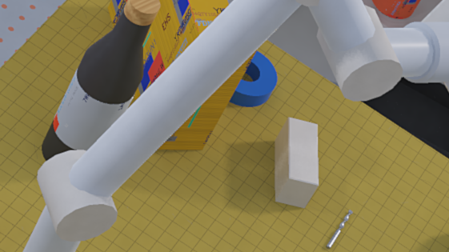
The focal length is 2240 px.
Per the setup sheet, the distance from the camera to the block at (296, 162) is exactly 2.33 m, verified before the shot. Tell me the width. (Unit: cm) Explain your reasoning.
Distance ~ 233.0 cm (from the question)
Endpoints: (275, 162), (317, 162)
Apparent span = 317 - 275 = 42 px
Real span = distance * apparent span / focal length = 233.0 * 42 / 2240 = 4.4 cm
